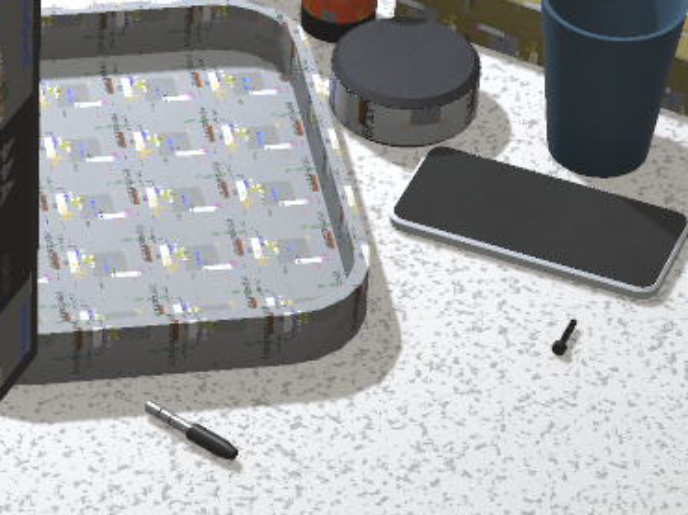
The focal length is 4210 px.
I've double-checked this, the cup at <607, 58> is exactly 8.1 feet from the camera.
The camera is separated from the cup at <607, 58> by 8.1 feet.
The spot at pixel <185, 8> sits 8.5 feet from the camera.
